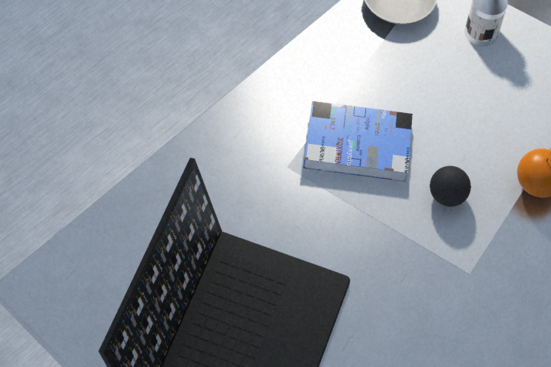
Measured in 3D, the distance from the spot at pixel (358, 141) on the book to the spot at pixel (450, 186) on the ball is 0.18 meters.
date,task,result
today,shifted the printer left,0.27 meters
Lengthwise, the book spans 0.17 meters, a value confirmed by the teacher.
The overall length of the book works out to 0.17 meters.
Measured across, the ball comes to 0.06 meters.
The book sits 2.35 meters from the camera.
